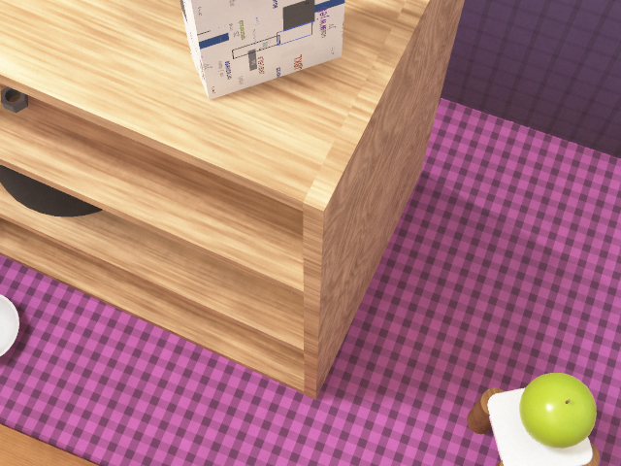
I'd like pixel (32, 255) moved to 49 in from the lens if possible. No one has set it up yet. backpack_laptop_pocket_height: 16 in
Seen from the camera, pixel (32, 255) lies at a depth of 42 in.
